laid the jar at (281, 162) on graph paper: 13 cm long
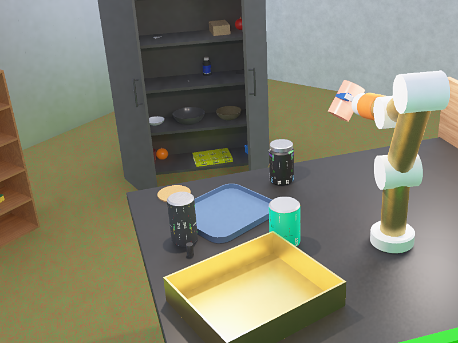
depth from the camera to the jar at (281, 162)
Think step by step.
Actual size ≈ 13.0 cm (your figure)
Edge pixels: (281, 139), (281, 185)
Size in the image = 185 - 139 = 46 px
Focal length ≈ 590 px
Depth = focal length * actual size / size in the image = 590 * 13.0 / 46 = 166.7 cm
